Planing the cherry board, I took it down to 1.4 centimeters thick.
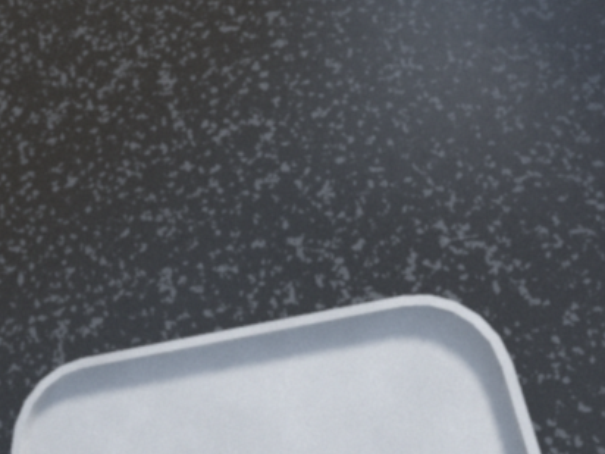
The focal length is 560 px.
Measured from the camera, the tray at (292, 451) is 25 centimeters away.
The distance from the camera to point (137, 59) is 35 centimeters.
